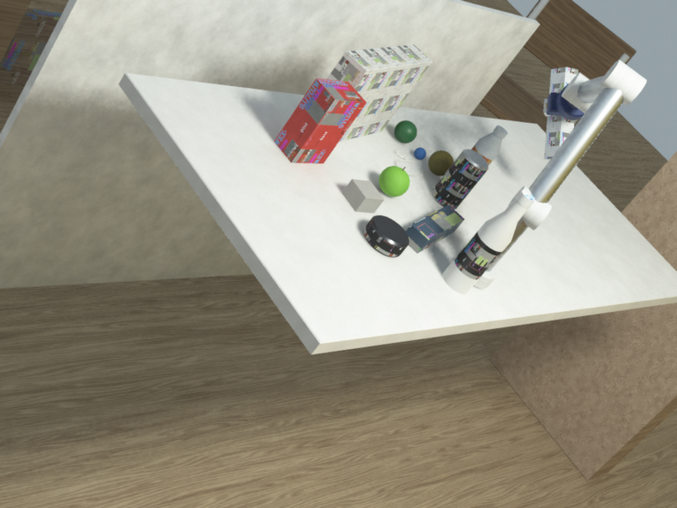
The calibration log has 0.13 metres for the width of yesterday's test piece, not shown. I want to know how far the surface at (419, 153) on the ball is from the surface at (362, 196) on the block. 0.39 metres
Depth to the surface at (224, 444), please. 2.66 metres
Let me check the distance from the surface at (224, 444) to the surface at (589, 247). 0.99 metres
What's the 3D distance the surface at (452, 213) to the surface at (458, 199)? 0.09 metres
